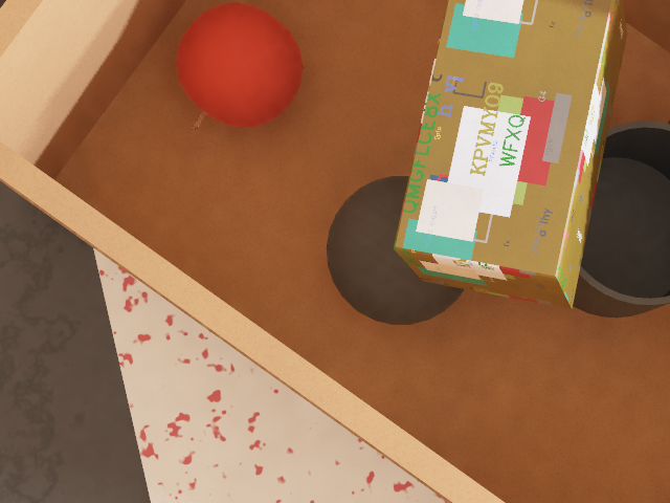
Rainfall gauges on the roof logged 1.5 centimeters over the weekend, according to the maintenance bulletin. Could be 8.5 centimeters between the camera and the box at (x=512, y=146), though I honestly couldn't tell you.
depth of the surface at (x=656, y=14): 86.3 centimeters.
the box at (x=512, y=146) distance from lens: 72.9 centimeters.
